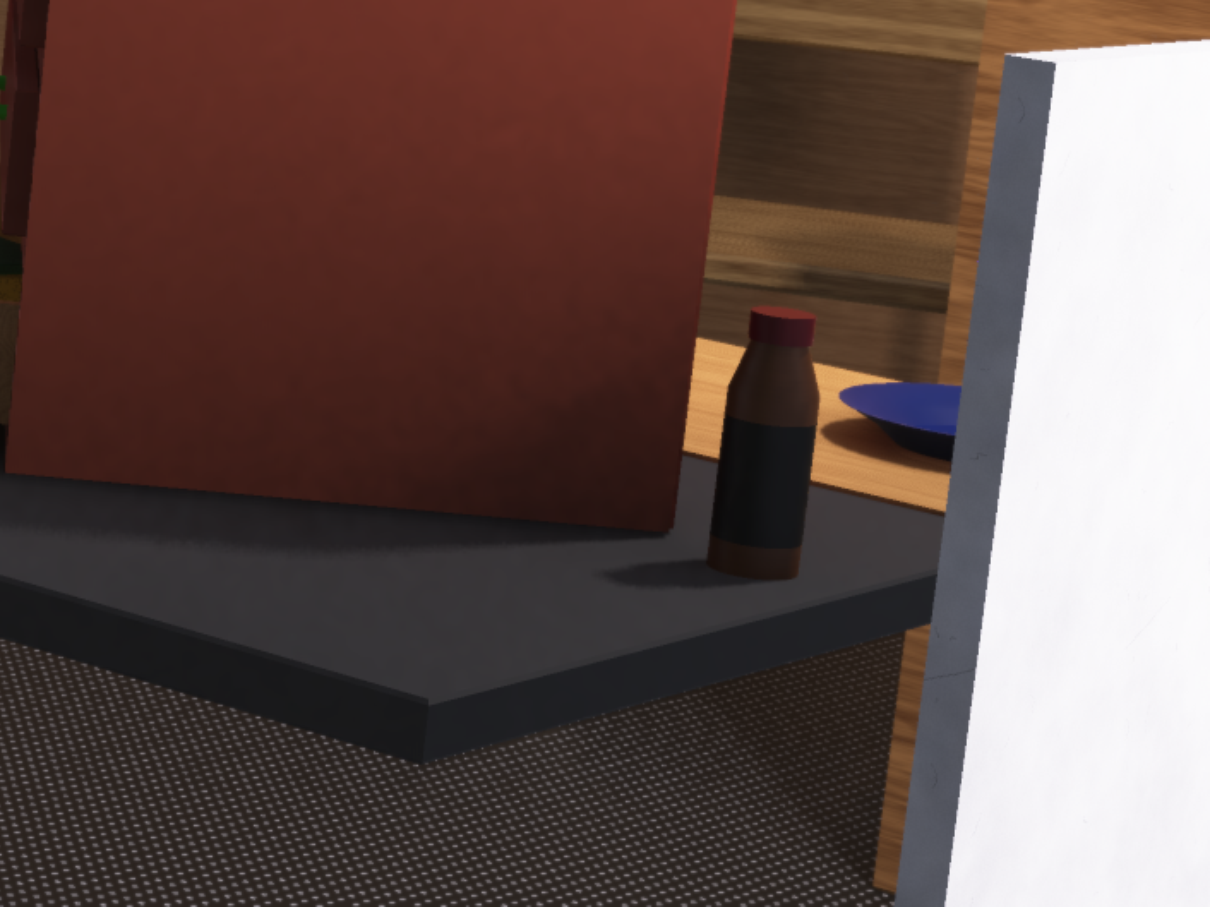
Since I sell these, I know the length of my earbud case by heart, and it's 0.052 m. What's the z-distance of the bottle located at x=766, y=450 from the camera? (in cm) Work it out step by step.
Real size ≈ 12.6 cm
Edges: (750, 578), (784, 308)
Size in the image = √((784 - 750)² + (578 - 308)²) = 272 px
Focal length ≈ 4390 px
Depth = focal length · real size / size in the image = 4390 · 12.6 / 272 = 203.4 cm
